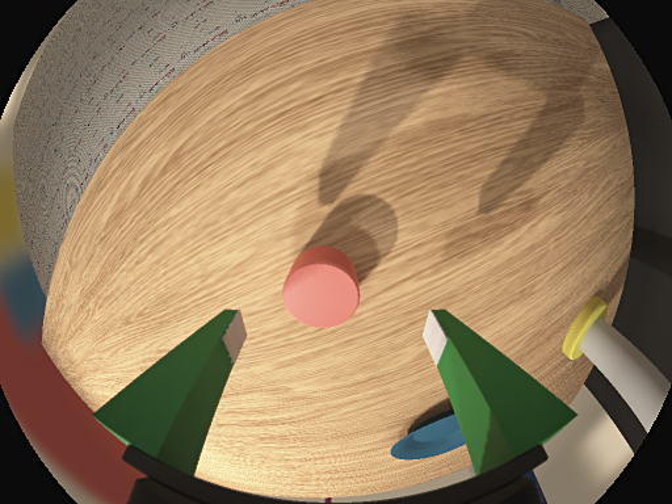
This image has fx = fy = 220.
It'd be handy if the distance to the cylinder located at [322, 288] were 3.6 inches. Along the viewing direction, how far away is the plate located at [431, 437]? Looks like 8 inches.
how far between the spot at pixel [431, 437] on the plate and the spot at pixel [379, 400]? About 5.5 inches, straight-line.
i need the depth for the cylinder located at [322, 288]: About 4.1 inches.
